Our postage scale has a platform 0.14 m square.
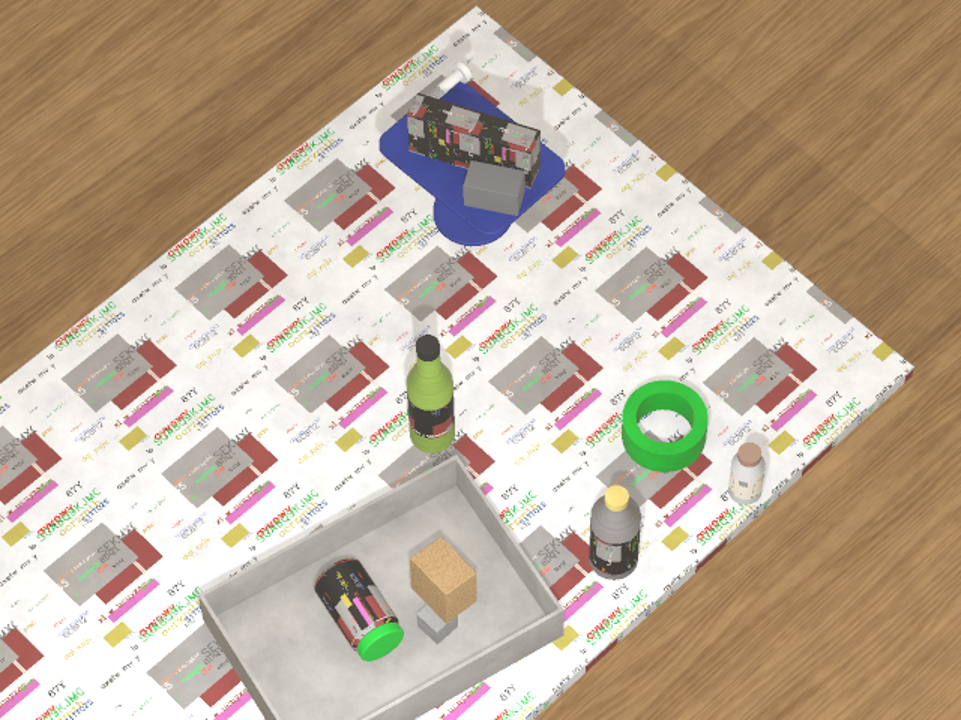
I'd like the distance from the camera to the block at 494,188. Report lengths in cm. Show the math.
Real span ≈ 5.6 cm
Edges: (490, 208), (498, 167)
Apparent span = √((498 - 490)² + (208 - 167)²) = 42 px
Focal length ≈ 3180 px
Depth = focal length · real span / apparent span = 3180 · 5.6 / 42 = 424.0 cm
